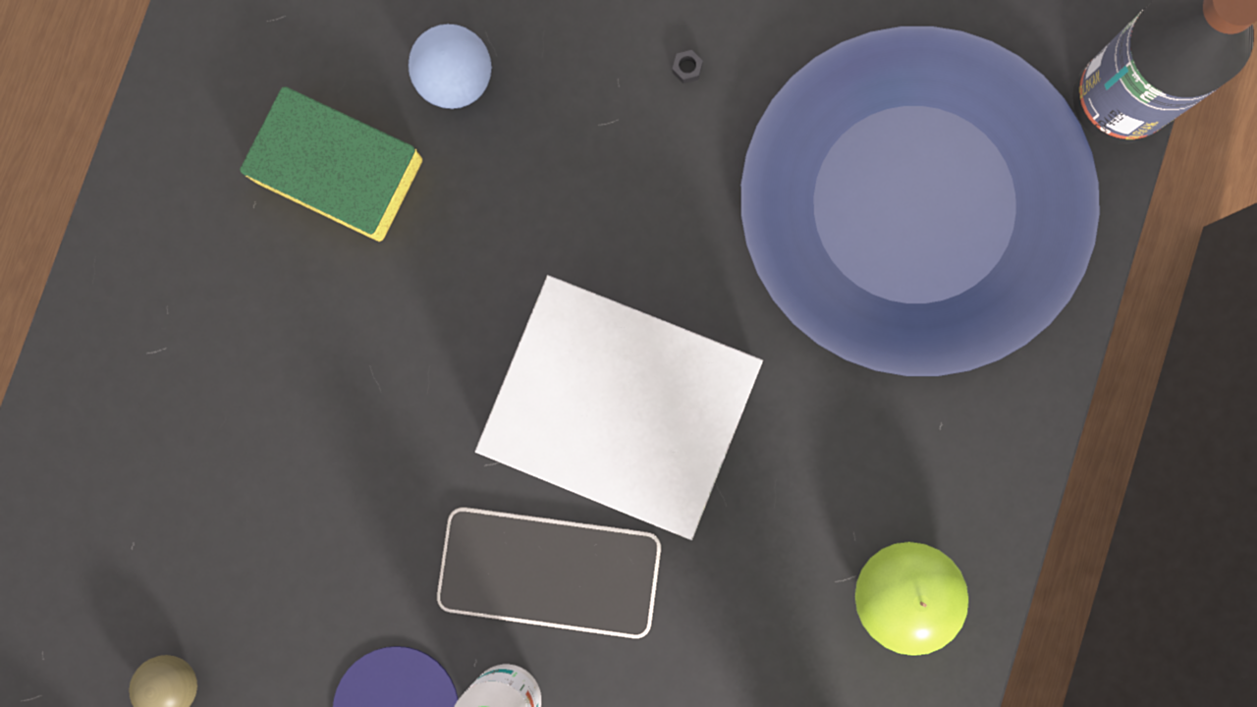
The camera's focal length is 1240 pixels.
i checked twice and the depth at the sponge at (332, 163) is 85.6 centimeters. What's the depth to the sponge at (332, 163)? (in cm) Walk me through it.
Distance = 85.6 cm, as given
There's nothing to calculate: the depth is 85.6 cm.
